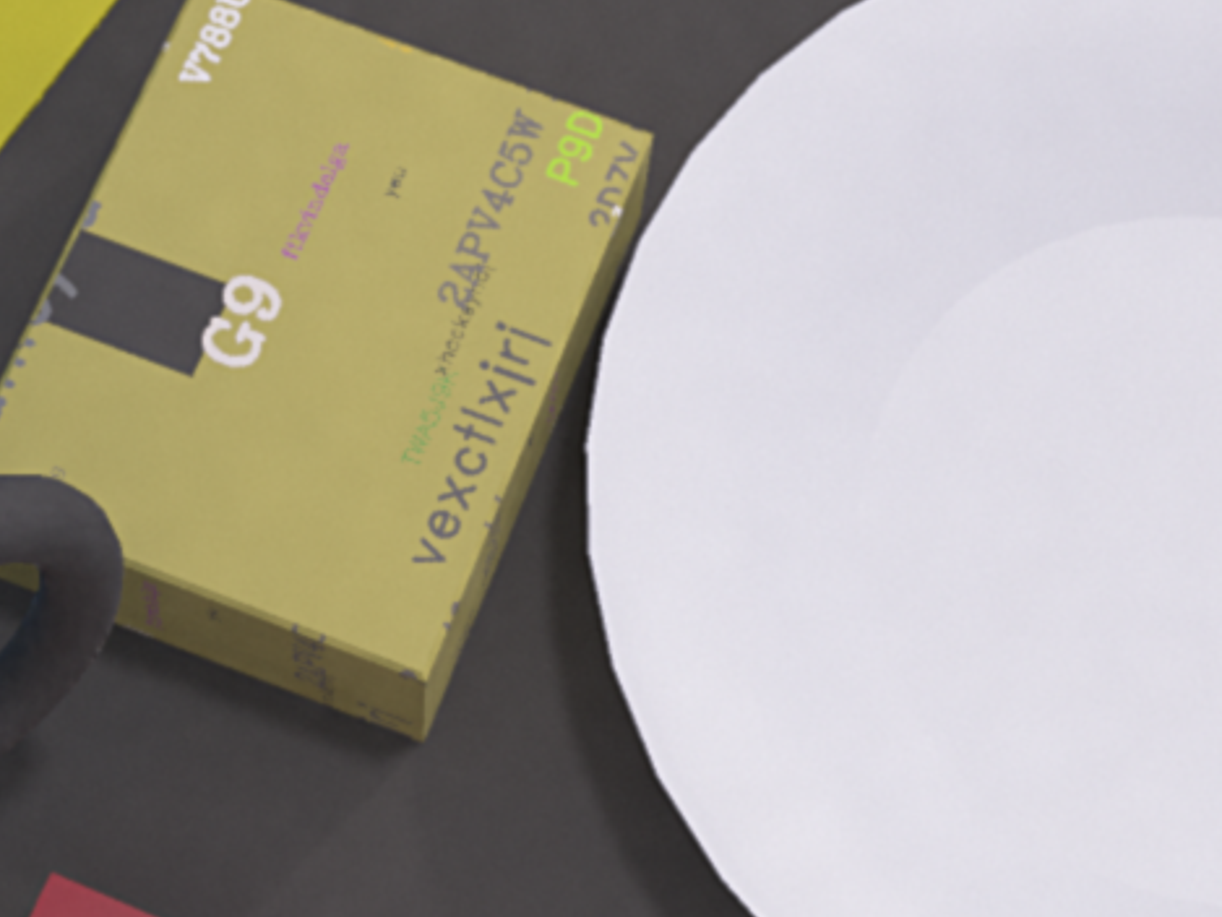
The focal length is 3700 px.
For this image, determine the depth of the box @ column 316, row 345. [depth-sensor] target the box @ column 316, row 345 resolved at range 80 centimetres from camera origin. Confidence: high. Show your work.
Distance from the camera = 80.0 cm (from the question)
There's nothing to calculate: the depth is 80.0 cm.
